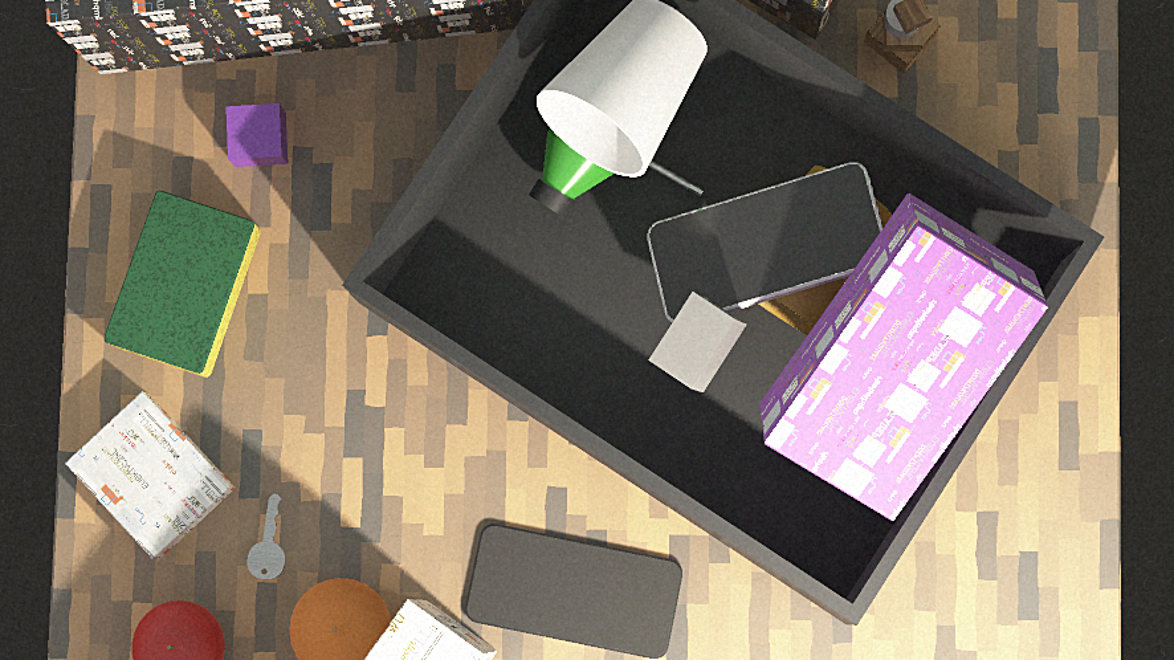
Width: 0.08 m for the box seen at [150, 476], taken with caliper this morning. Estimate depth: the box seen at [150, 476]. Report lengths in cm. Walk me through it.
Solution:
True size: about 8.0 cm (as stated)
Opposite edges: (105, 427), (195, 524)
Size in pixels = sqrt((195 - 105)^2 + (524 - 427)^2) = 132 px
Focal length: about 3050 px
Depth = focal length * true size / size in pixels = 3050 * 8.0 / 132 = 184.8 cm
